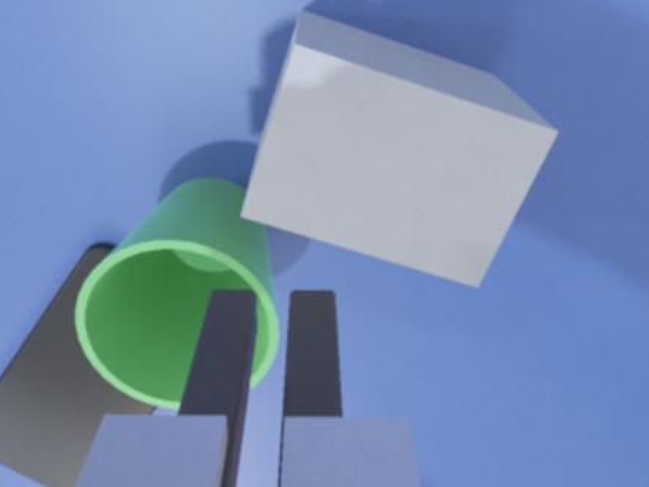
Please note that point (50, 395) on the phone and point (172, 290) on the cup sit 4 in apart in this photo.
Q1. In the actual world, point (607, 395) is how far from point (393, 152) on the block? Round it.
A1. Straight line: 8 in.

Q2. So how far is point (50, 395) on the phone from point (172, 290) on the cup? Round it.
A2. 4 in

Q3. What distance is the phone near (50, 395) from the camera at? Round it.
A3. 12 in from the camera.

